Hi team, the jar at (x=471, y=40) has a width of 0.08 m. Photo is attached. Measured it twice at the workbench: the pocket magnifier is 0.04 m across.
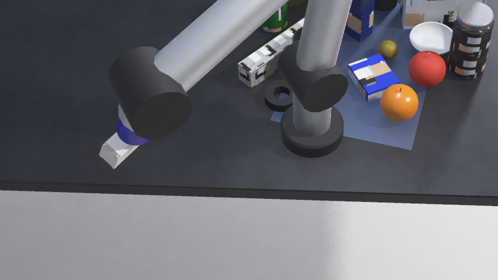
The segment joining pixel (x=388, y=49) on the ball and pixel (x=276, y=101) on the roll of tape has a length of 0.28 m.
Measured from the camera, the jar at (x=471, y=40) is 2.01 m away.
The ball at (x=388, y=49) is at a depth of 2.11 m.
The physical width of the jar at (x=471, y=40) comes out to 0.08 m.
